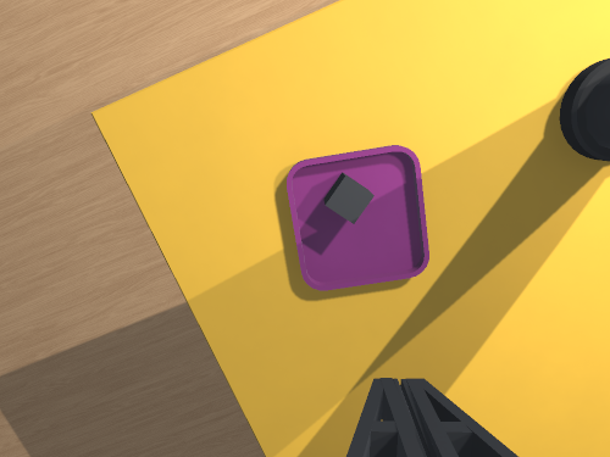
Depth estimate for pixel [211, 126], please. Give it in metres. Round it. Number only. 0.38
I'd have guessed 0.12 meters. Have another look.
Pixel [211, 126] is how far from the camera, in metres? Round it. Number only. 0.38
